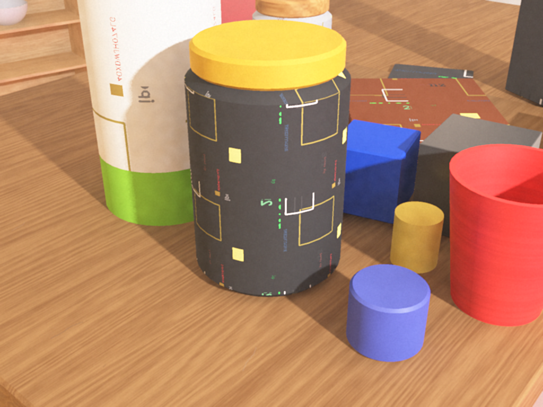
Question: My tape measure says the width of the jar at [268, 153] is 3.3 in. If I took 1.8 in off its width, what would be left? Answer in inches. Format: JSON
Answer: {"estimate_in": 1.5}

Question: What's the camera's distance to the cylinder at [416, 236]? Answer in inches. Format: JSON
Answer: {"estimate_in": 15.1}

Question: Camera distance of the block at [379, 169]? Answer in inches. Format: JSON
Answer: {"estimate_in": 16.7}

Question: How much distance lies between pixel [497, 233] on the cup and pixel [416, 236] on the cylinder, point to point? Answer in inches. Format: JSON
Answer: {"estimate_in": 2.7}

